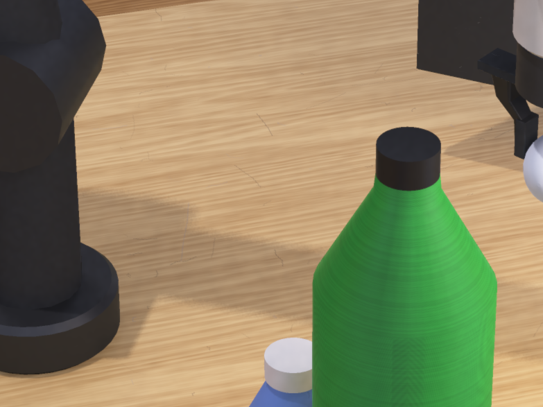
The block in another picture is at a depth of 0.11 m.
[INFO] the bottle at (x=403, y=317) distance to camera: 1.25 m
